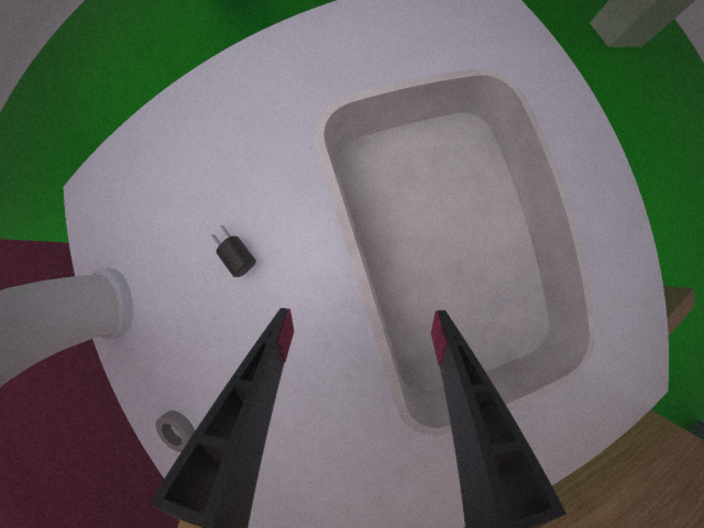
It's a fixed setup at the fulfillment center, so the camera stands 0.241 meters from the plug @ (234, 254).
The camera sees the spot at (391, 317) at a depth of 0.251 meters.
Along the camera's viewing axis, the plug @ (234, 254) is 0.241 meters out.
